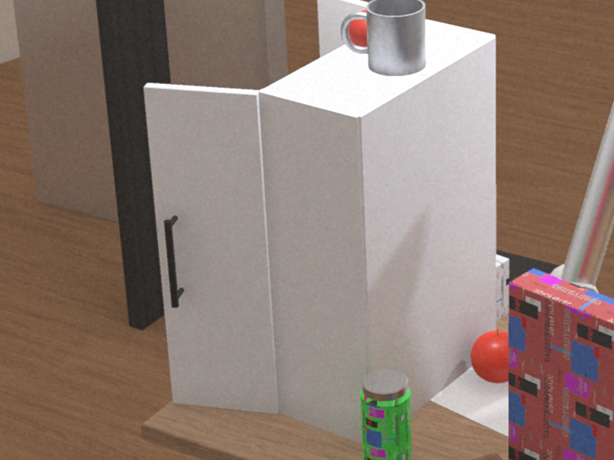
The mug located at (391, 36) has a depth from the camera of 9 feet.
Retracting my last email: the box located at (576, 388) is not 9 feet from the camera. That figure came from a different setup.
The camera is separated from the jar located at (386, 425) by 9 feet.
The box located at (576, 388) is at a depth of 8 feet.
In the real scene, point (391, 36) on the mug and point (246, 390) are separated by 2 feet, point to point.
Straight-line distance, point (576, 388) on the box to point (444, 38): 2 feet.
